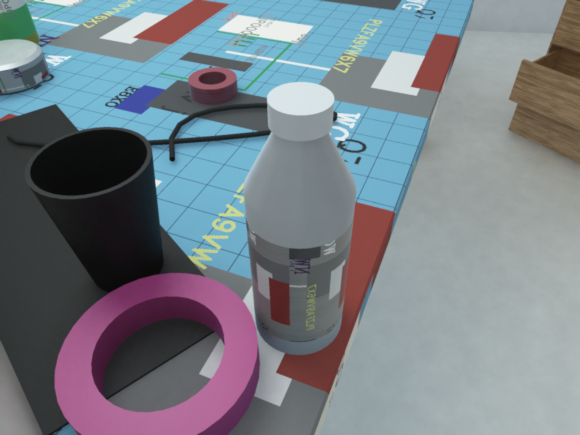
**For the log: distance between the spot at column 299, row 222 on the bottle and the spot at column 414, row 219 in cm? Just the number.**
134.5

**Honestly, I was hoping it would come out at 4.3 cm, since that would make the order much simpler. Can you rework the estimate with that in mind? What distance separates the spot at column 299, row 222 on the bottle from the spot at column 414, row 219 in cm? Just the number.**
134.5

